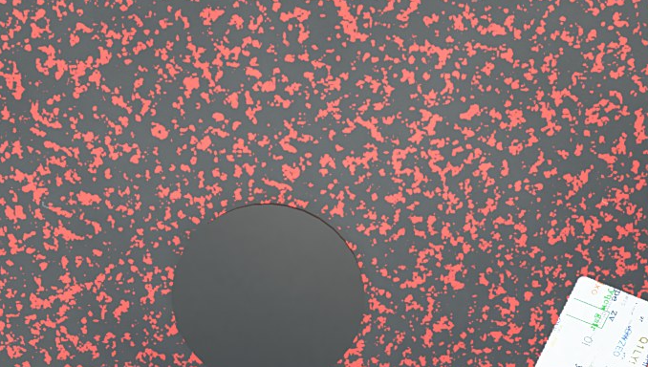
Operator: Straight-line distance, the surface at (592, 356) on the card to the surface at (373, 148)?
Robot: ~16 centimeters
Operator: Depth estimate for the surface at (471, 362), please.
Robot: ~26.6 centimeters
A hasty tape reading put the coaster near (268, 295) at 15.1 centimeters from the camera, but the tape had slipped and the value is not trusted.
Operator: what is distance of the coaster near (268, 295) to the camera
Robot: ~26.1 centimeters
